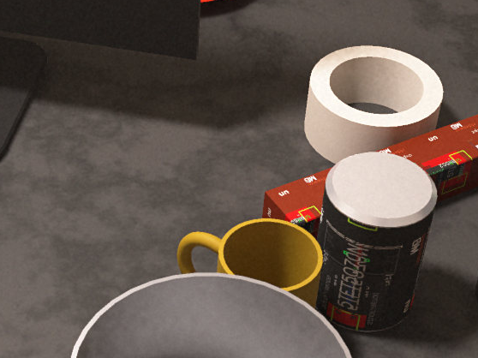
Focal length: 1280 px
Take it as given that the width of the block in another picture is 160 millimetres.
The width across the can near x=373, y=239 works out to 72 millimetres.
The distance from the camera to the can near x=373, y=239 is 835 millimetres.
